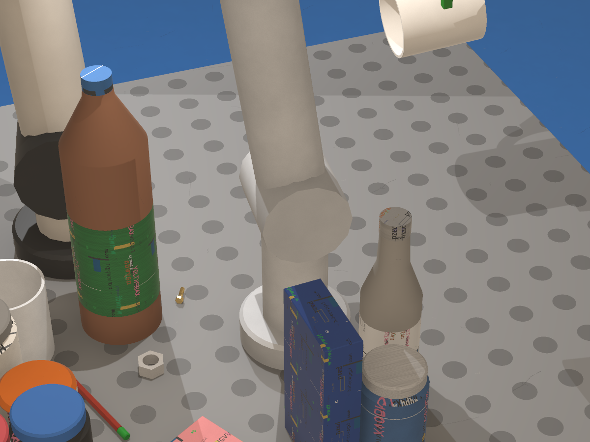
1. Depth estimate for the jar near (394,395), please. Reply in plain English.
Seen from the camera, the jar near (394,395) lies at a depth of 122.7 cm.
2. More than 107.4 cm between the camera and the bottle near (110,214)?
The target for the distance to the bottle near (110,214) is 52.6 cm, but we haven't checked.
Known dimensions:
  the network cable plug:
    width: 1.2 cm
yes
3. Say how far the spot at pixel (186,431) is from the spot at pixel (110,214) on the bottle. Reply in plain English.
In the real scene, the spot at pixel (110,214) on the bottle and the spot at pixel (186,431) are separated by 22.5 cm, point to point.
